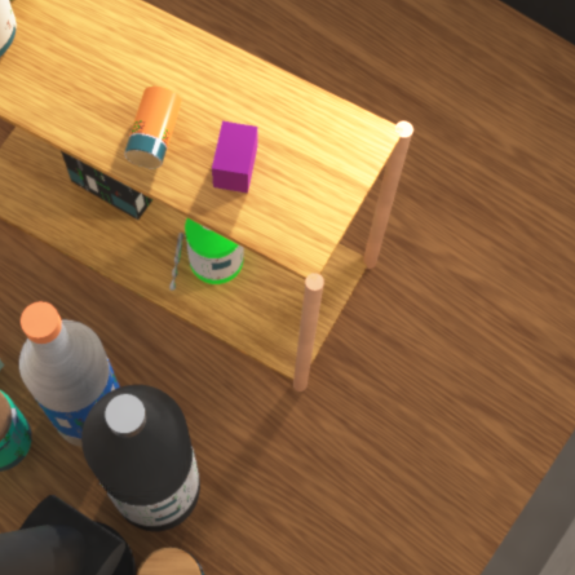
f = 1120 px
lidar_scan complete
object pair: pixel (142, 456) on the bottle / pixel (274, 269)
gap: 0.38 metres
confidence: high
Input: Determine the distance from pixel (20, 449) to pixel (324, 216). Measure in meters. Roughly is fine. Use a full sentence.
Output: The direct distance between pixel (20, 449) and pixel (324, 216) works out to 0.42 metres.
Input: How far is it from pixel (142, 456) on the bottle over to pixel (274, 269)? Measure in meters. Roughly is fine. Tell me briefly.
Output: Straight-line distance, pixel (142, 456) on the bottle to pixel (274, 269): 0.38 metres.
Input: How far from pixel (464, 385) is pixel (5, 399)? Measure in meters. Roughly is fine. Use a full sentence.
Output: From pixel (5, 399) to pixel (464, 385) it is 0.47 metres.
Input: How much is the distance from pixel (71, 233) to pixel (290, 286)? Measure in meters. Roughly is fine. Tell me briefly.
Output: Straight-line distance, pixel (71, 233) to pixel (290, 286): 0.25 metres.
